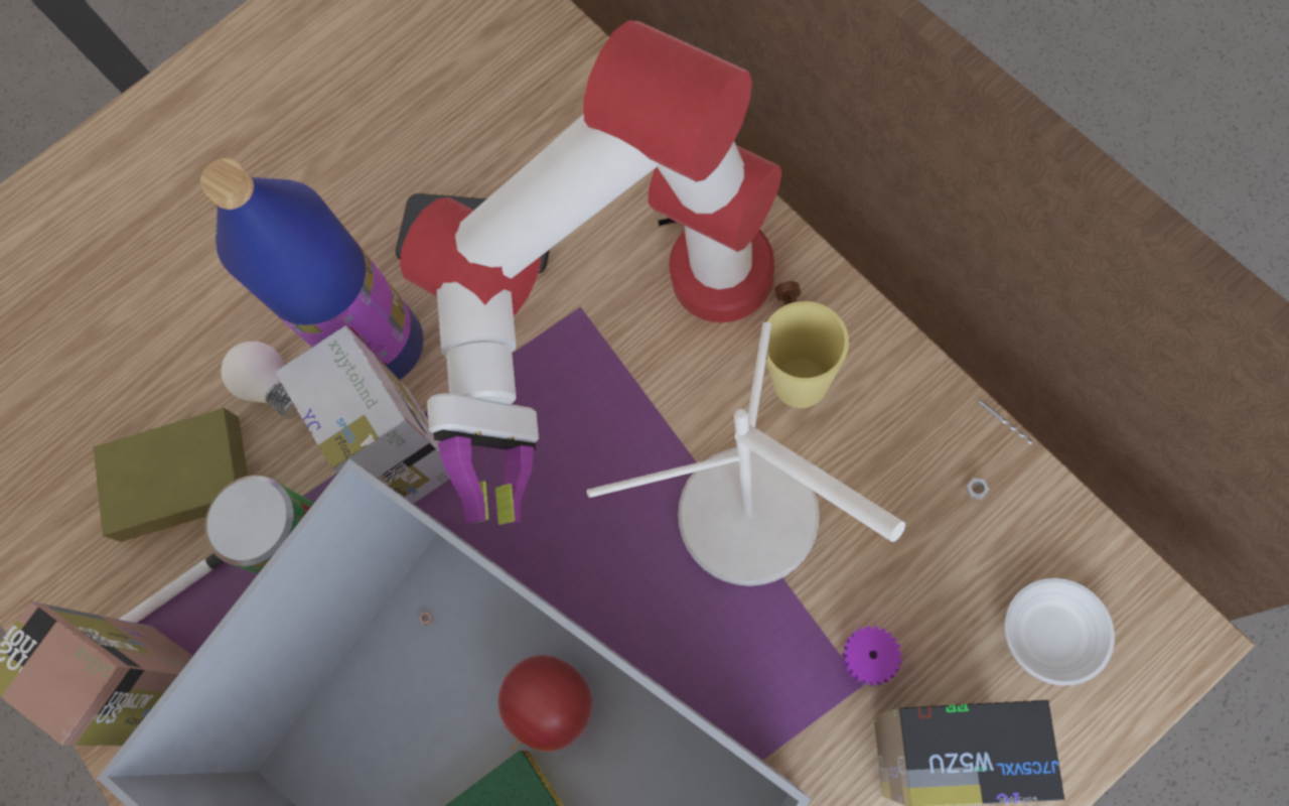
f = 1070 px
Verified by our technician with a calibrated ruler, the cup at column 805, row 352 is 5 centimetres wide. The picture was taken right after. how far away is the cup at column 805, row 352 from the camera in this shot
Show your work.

Actual span = 5.0 cm (from the question)
Endpoints: (768, 352), (845, 356)
Span in pixels = √((845 − 768)² + (356 − 352)²) = 77 px
Depth = focal length × actual span ÷ span in pixels = 1070 × 5.0 ÷ 77 = 69.5 cm
